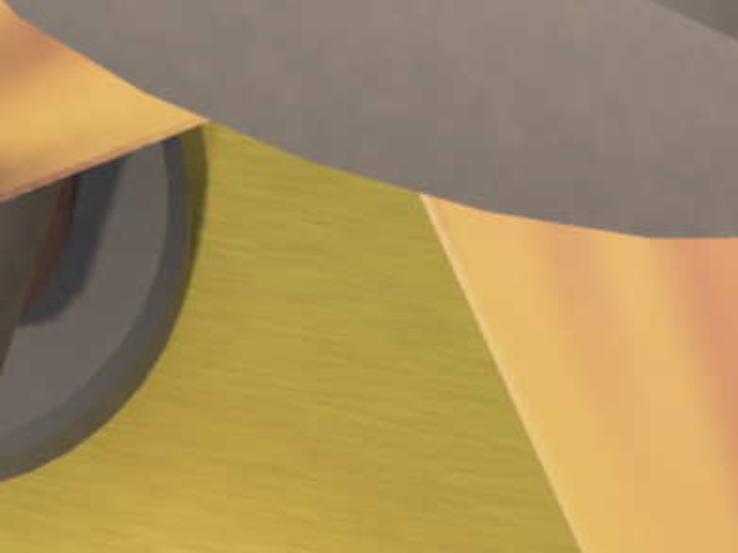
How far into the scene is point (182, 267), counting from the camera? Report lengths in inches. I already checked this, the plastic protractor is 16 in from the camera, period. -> 26
